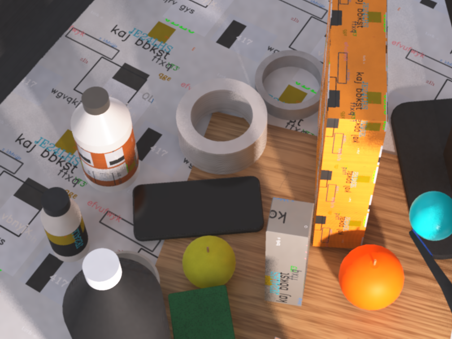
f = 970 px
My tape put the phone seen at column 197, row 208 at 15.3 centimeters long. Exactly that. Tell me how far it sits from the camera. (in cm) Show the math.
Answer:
Real span = 15.3 cm (as stated)
Endpoints: (133, 213), (262, 203)
Span in the image = √((262 − 133)² + (213 − 203)²) = 129 px
Distance = focal length × real span / span in the image = 970 × 15.3 / 129 = 115.0 cm
